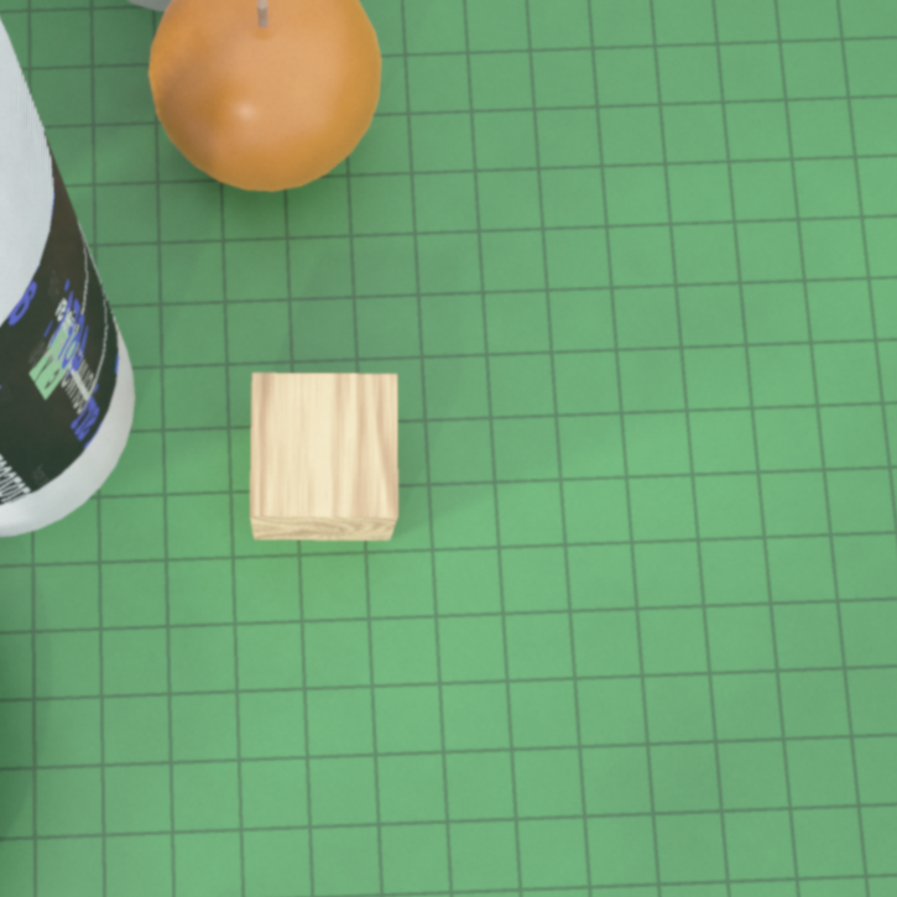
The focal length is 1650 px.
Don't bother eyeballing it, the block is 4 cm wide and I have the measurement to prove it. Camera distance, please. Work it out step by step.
Real size = 4.0 cm (from the question)
Opposite edges: (251, 457), (396, 457)
Size in the image = 396 - 251 = 145 px
Depth = focal length × real size / size in the image = 1650 × 4.0 / 145 = 45.5 cm
